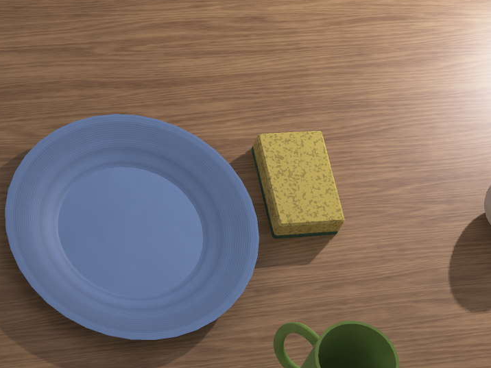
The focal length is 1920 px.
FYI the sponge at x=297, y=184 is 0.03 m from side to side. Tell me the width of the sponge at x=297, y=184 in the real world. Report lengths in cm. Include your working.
Actual span ≈ 3.0 cm (your figure)
So the width is 3.0 cm.
